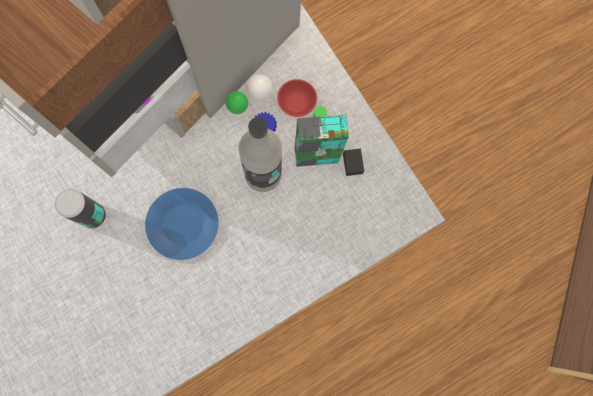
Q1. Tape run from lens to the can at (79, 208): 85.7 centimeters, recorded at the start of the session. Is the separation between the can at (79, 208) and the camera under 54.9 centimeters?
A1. no

